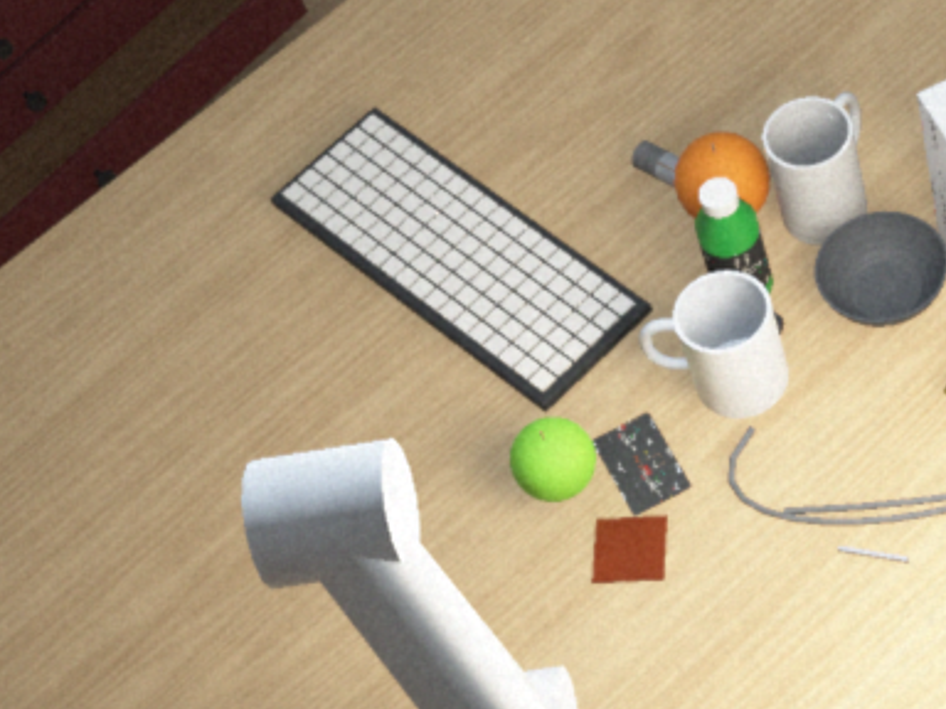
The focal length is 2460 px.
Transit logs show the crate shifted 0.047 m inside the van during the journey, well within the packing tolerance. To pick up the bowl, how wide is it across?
0.1 m

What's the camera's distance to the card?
2.02 m

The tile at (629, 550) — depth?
1.98 m

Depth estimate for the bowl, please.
2.08 m

